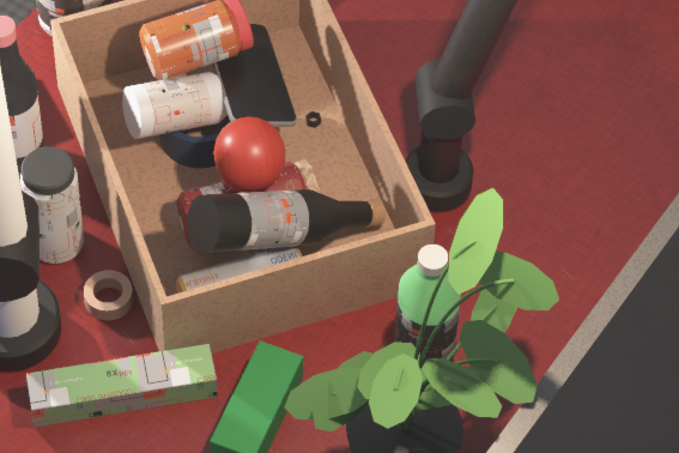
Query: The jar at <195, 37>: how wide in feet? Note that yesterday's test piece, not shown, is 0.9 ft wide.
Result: The true width of the jar at <195, 37> is 0.2 ft.
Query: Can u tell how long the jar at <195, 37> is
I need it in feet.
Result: The span of the jar at <195, 37> along its longest direction is 0.4 ft.
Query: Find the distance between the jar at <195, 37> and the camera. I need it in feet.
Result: The distance from the camera to the jar at <195, 37> is 8.7 ft.
